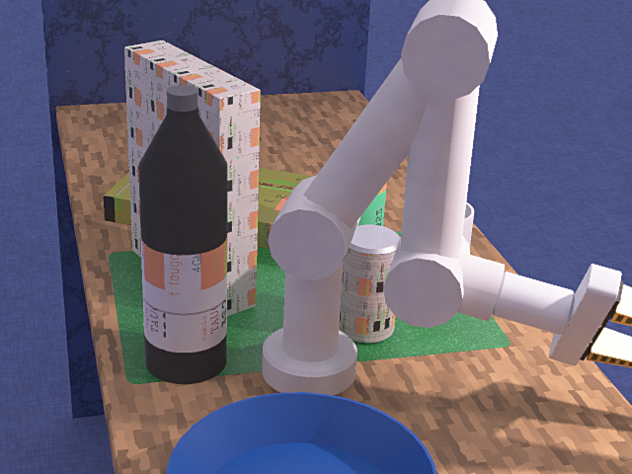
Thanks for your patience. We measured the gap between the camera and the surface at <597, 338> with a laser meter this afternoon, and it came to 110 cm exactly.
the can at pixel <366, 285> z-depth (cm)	122
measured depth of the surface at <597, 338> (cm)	110
